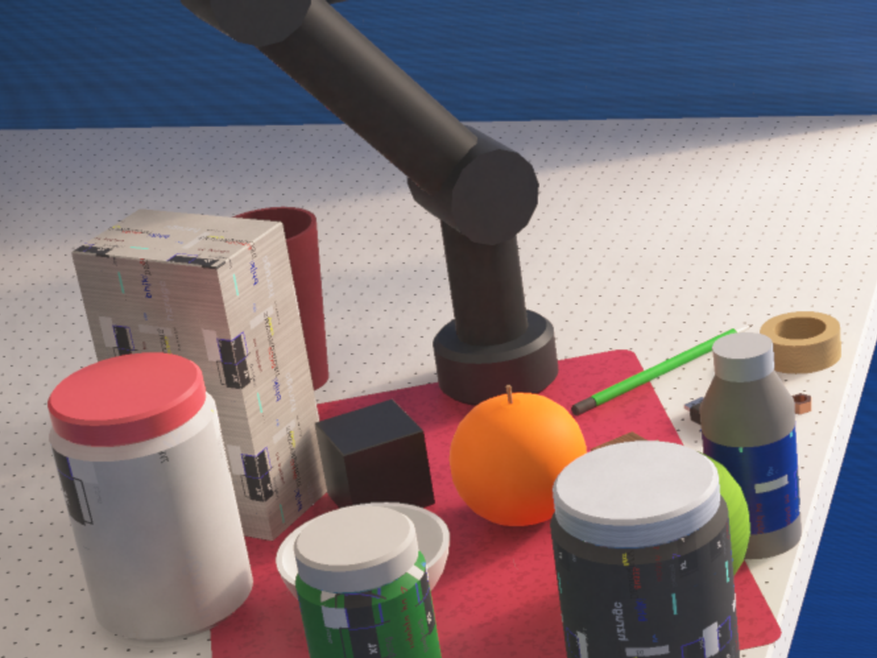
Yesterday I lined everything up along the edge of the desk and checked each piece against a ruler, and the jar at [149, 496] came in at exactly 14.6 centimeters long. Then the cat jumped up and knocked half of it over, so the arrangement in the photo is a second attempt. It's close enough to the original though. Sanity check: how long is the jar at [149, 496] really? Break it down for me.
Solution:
Physical size ≈ 14.6 cm (your figure)
So the length is 14.6 cm.
